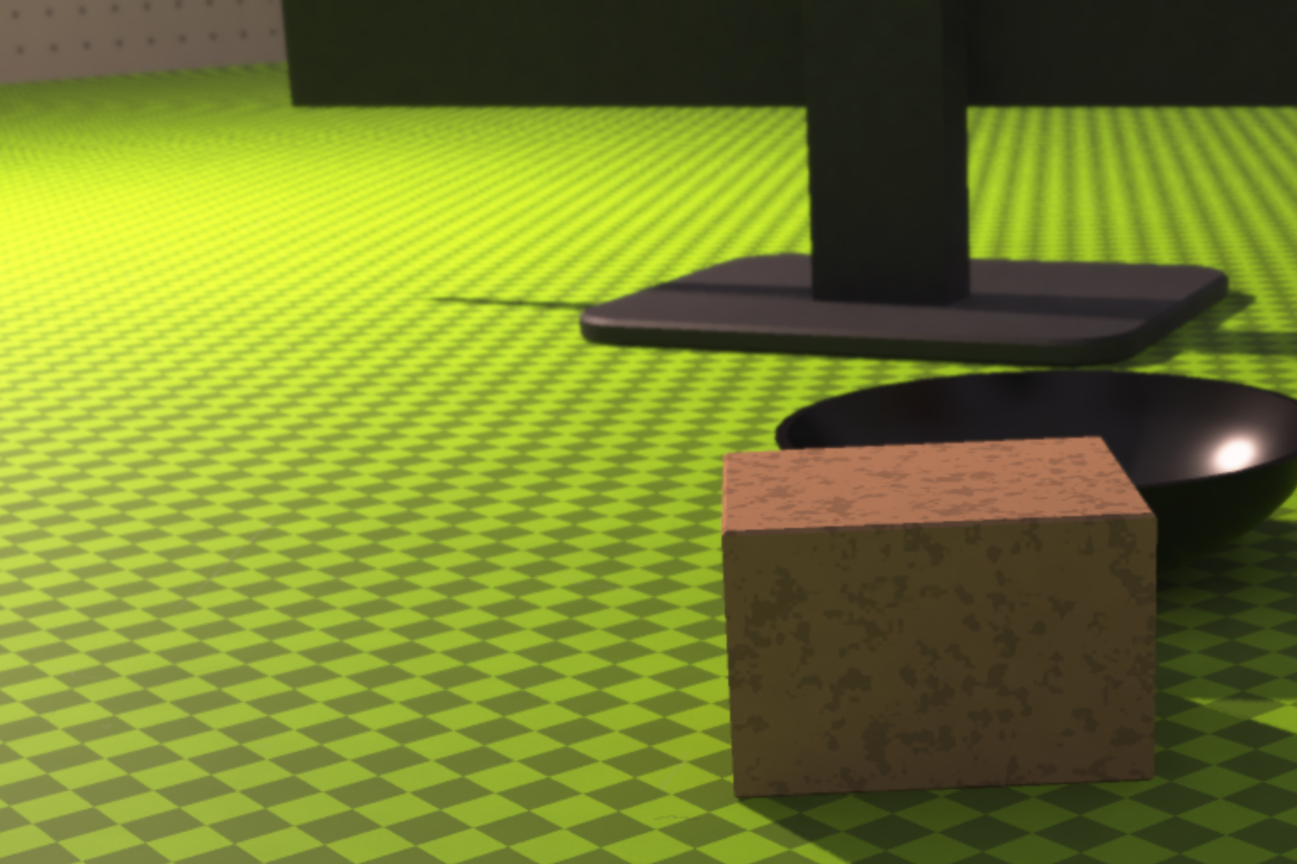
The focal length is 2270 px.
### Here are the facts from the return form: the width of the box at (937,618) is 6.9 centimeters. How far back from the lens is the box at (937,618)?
approximately 36.5 centimeters

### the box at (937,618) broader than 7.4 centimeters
no

